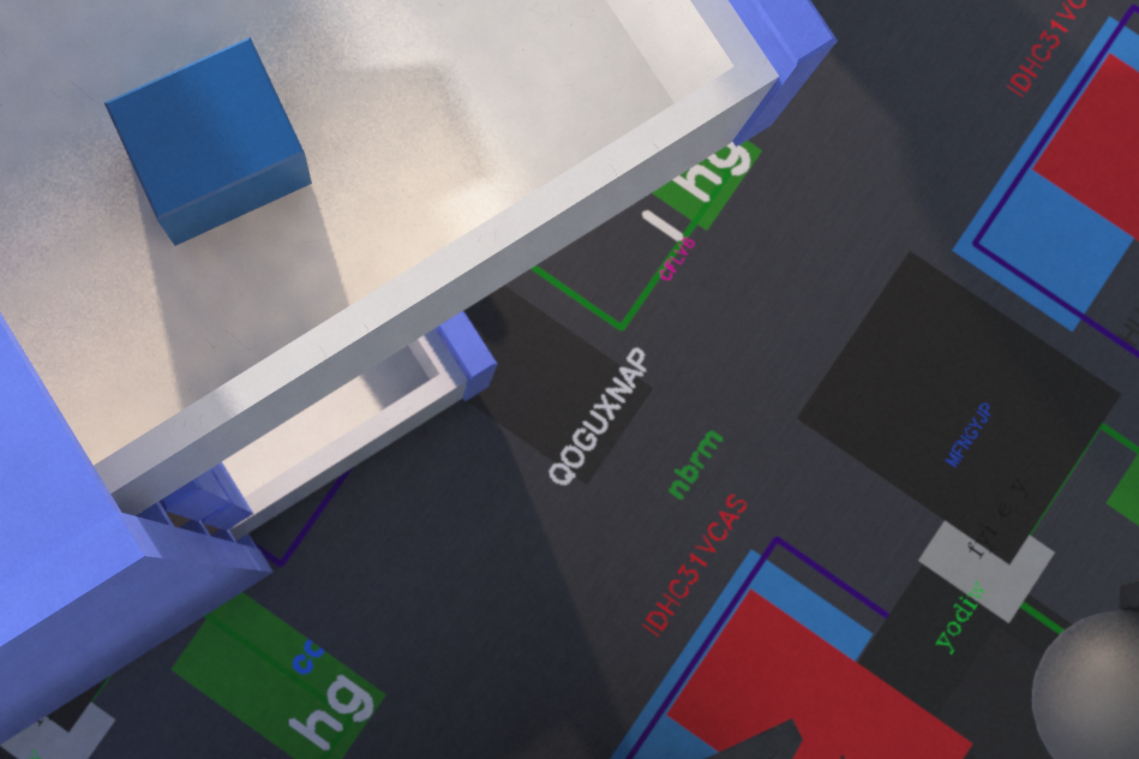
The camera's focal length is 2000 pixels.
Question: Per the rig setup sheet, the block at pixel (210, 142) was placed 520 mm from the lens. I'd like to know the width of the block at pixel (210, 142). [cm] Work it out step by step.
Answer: Depth ~ 52.0 cm (as stated)
Edge pixels: (136, 175), (284, 108)
Apparent size = sqrt((284 - 136)**2 + (175 - 108)**2) = 162 px
Physical size = depth * apparent size / focal length = 52.0 * 162 / 2000 = 4.2 cm
